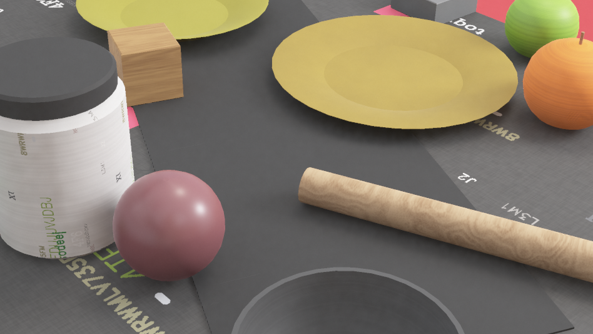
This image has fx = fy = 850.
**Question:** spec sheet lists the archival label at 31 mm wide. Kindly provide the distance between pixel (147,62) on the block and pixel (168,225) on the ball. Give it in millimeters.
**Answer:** 236

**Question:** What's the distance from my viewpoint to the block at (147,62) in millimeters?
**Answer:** 682

